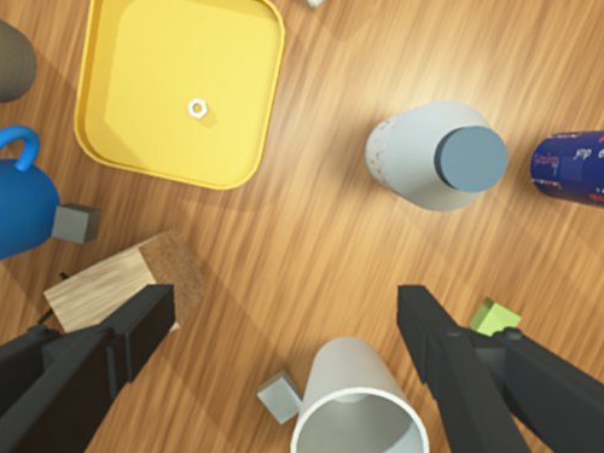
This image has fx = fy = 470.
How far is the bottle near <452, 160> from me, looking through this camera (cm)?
Roughly 20.7 cm

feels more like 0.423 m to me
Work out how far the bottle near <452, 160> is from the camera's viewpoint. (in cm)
Roughly 20.7 cm

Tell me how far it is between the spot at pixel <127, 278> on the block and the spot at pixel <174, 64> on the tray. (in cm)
Roughly 17.1 cm

